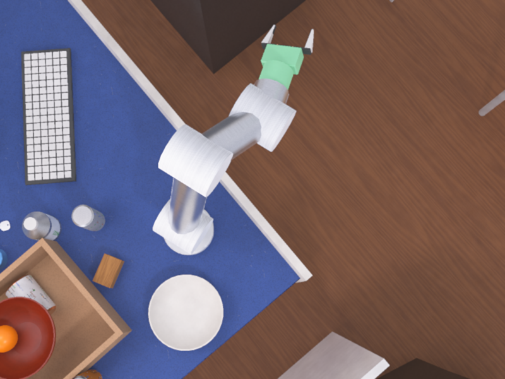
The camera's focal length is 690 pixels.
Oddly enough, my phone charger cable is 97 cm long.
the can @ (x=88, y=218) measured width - 5 cm
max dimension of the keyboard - 35 cm
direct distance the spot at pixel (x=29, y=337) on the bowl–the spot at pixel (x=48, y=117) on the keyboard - 56 cm
